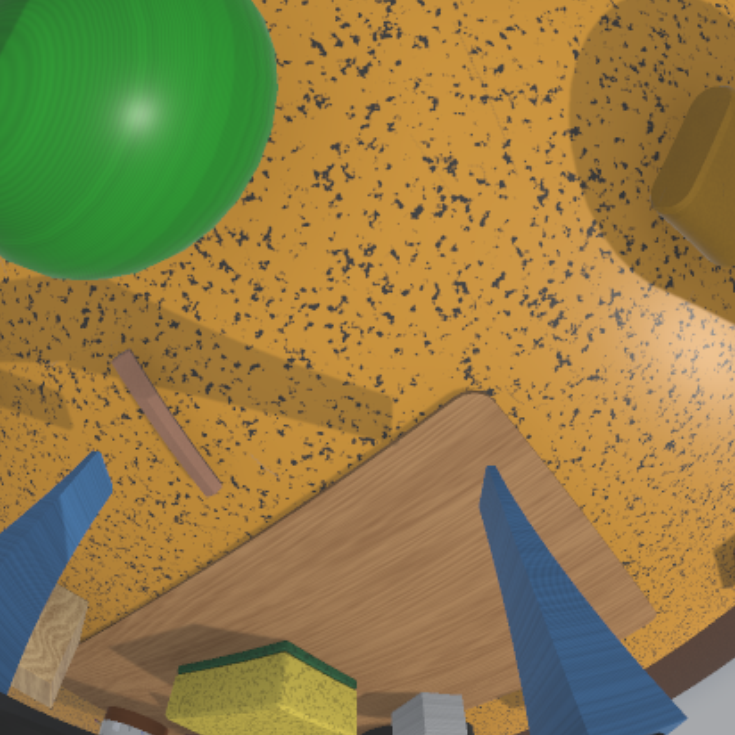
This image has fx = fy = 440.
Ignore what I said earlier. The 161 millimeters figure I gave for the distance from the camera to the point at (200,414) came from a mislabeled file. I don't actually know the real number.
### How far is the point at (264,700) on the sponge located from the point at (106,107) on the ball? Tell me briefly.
I get 212 millimeters.

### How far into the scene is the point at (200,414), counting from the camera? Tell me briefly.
The point at (200,414) sits about 129 millimeters away.

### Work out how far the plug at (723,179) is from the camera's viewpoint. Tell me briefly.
77 millimeters.

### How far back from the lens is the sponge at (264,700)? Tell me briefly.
I'd say 153 millimeters.

